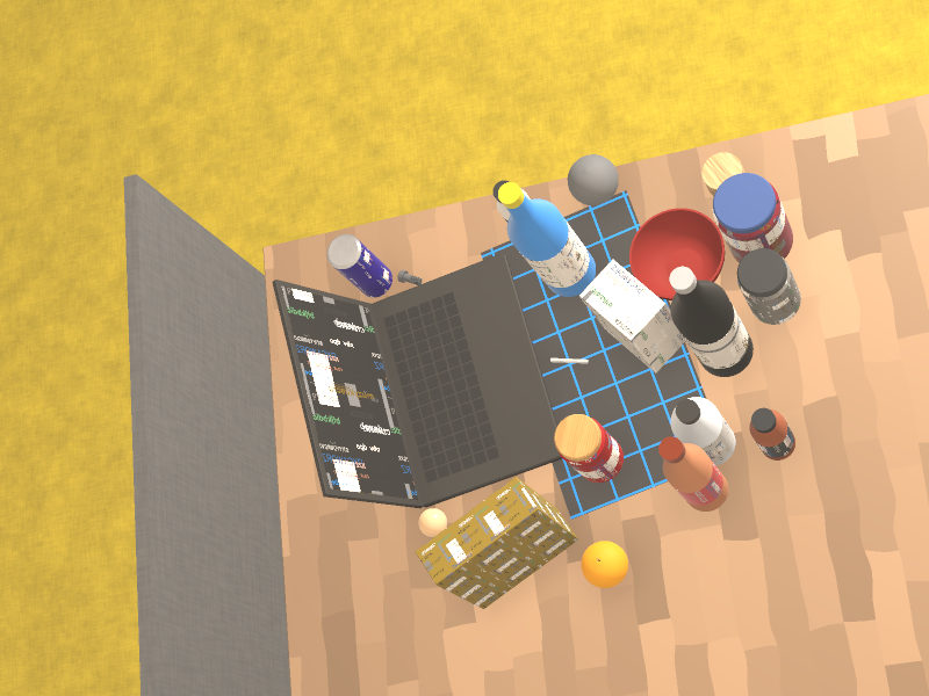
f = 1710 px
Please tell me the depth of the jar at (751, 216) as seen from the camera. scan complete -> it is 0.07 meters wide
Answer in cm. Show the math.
Real size ≈ 7.0 cm (as stated)
Edge pixels: (721, 231), (782, 207)
Size in pixels = √((782 − 721)² + (231 − 207)²) = 66 px
Distance = focal length × real size ÷ size in pixels = 1710 × 7.0 ÷ 66 = 181.4 cm
